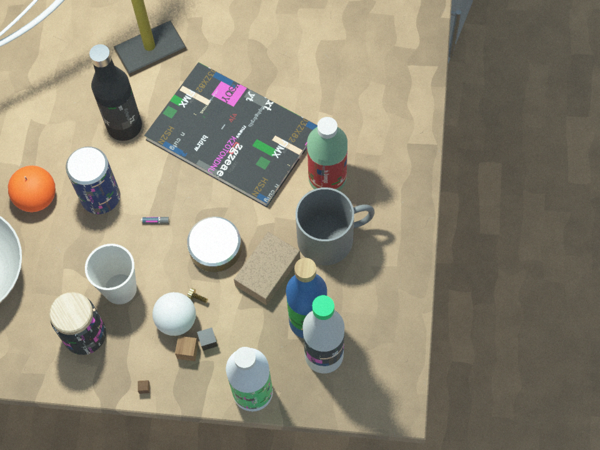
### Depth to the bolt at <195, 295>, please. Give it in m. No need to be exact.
1.8m

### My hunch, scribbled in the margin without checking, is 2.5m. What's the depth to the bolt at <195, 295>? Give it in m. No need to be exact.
1.8m

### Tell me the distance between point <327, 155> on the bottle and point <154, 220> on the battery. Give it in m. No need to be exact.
0.3m

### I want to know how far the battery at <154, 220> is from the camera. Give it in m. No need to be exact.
1.9m

